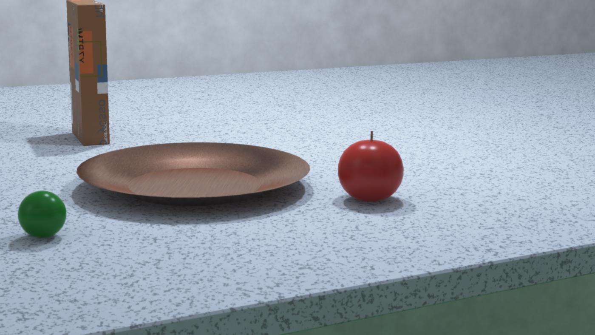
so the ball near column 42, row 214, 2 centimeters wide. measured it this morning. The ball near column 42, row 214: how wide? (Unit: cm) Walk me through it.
Physical size = 2.0 cm, as given
Answer: 2.0 cm
